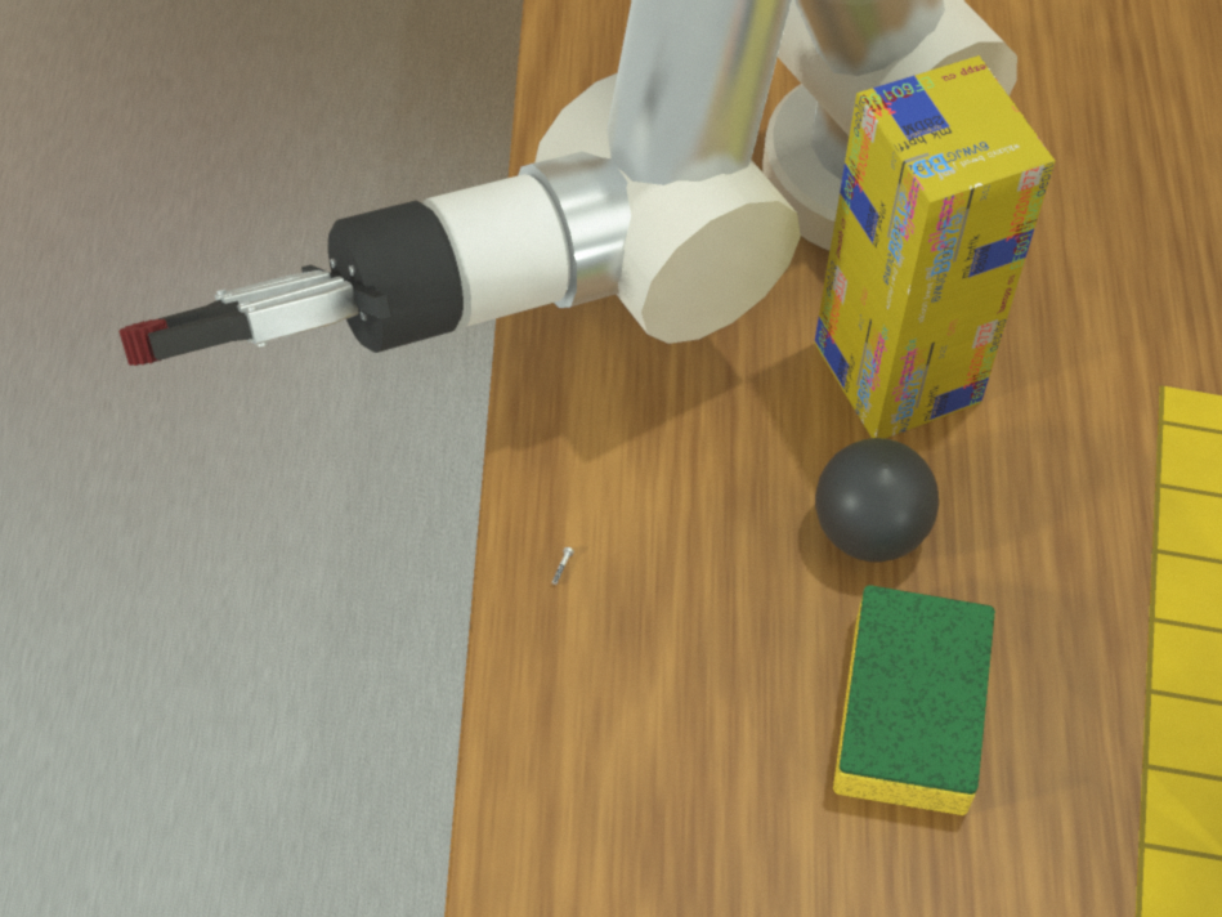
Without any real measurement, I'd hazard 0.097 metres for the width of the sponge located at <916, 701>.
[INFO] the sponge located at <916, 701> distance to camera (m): 0.983
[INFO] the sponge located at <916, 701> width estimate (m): 0.071
